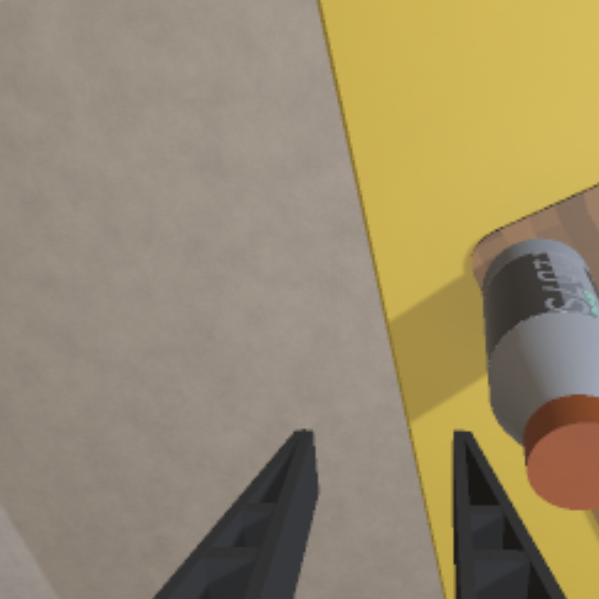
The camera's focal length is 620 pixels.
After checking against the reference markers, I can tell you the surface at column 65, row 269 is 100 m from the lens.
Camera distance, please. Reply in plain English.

Roughly 1.128 m. The 100 m figure must have the wrong number or unit.

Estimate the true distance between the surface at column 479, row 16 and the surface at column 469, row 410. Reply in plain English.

Roughly 0.174 m.

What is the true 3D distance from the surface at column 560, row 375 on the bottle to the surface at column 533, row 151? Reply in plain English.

I'd say 0.109 m.

